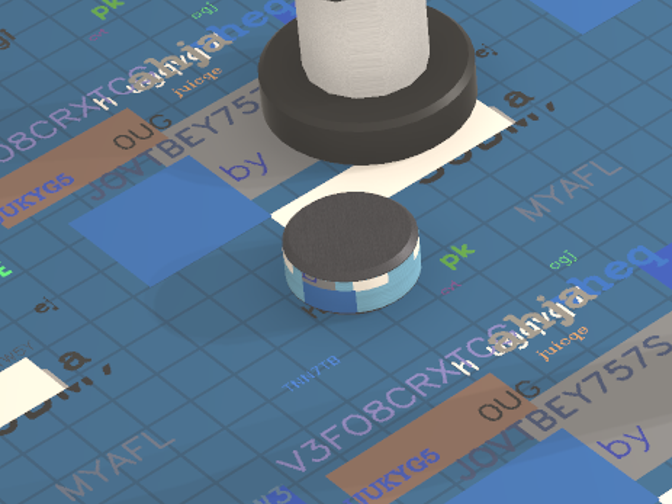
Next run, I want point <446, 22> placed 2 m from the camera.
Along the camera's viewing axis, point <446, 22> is 2.8 m out.
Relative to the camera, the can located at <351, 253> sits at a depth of 2.6 m.
